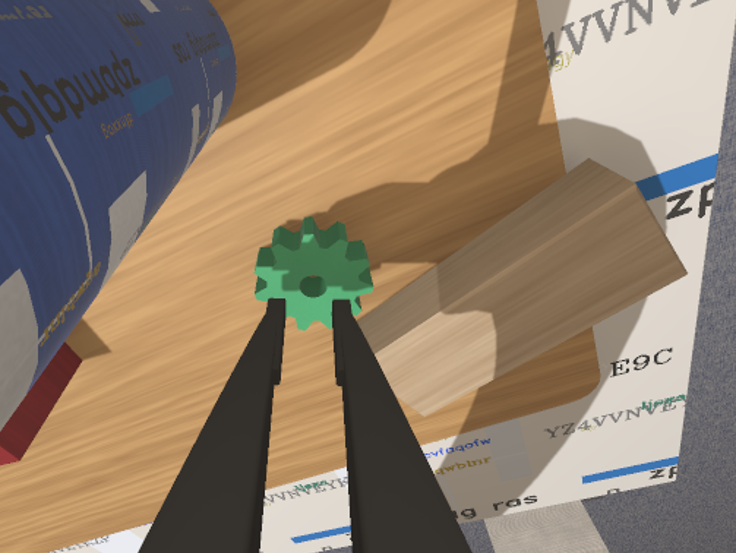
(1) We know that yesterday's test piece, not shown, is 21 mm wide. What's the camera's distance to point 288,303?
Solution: 162 mm
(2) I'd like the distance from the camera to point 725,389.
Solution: 1388 mm
